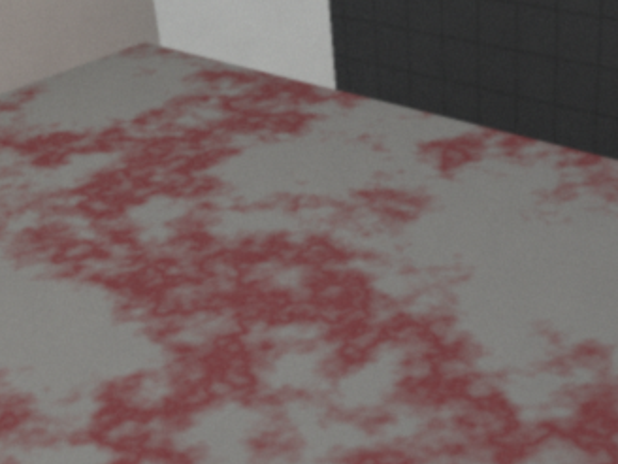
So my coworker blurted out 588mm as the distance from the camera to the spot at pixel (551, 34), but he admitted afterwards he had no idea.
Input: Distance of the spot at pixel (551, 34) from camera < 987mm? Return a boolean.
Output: True
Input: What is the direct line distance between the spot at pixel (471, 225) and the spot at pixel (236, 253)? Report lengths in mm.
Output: 96
